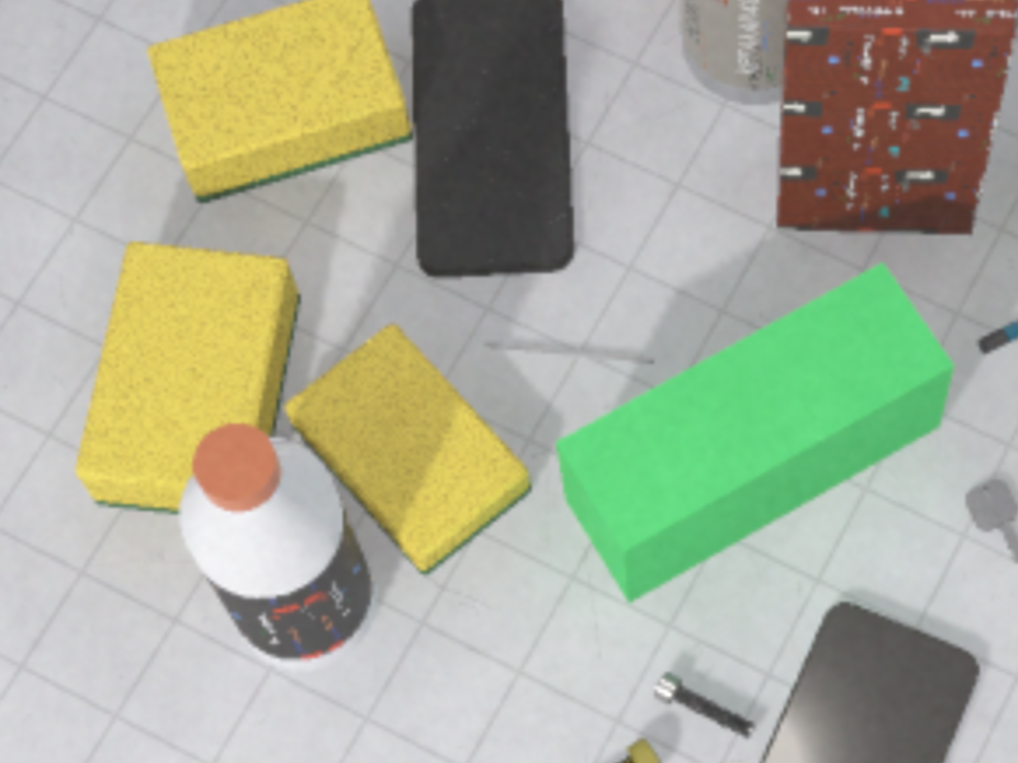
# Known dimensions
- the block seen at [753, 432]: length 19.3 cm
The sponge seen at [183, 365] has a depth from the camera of 121.6 cm.
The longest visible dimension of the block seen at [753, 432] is 19.3 cm.
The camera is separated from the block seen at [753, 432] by 116.4 cm.
